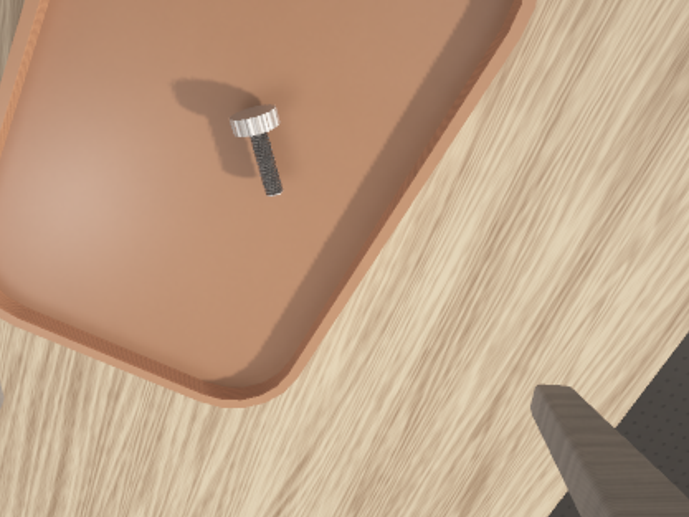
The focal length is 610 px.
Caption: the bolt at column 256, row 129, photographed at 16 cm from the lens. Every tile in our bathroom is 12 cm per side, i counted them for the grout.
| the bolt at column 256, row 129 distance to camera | 16 cm |
